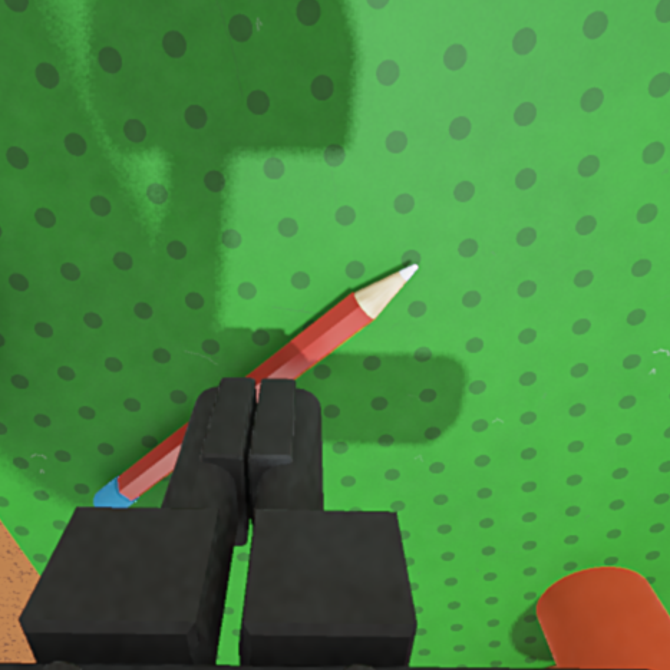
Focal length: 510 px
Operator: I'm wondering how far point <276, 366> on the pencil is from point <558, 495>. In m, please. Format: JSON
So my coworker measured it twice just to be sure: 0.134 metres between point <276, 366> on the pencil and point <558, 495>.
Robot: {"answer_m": 0.134}
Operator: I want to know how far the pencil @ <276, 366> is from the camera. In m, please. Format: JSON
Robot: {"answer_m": 0.169}
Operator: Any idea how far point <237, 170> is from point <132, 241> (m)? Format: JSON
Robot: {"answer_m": 0.041}
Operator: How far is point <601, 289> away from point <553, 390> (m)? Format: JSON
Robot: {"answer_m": 0.041}
